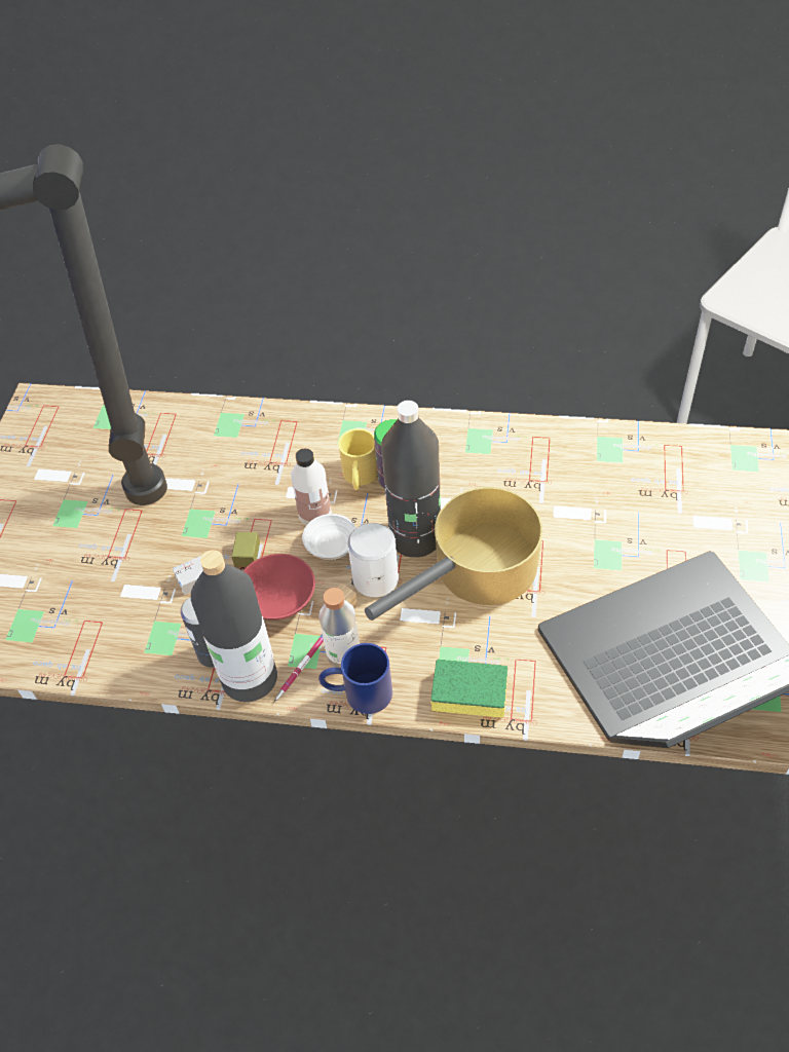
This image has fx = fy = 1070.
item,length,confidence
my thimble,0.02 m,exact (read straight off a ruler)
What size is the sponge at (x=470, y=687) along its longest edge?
approx. 0.11 m
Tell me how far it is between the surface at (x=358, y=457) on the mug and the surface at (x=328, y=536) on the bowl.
approx. 0.14 m
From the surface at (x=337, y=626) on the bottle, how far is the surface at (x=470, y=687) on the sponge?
approx. 0.22 m
